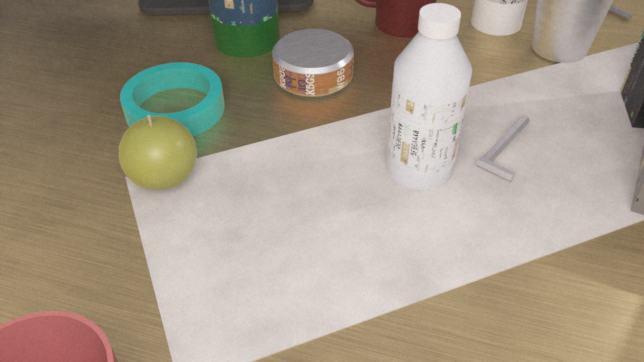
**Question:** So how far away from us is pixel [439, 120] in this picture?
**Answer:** 48.2 cm

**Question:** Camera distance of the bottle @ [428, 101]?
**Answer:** 46.9 cm

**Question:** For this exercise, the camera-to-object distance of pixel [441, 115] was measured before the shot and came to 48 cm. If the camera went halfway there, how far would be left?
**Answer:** 24 cm

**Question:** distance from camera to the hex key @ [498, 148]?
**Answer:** 56.1 cm

